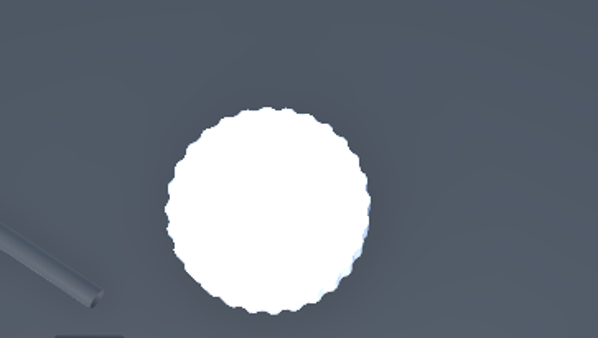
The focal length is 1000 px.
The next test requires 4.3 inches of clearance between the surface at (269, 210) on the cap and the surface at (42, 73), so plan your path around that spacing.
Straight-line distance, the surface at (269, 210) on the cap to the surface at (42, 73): 3.4 inches.
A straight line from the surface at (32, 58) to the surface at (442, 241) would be 5.4 inches long.
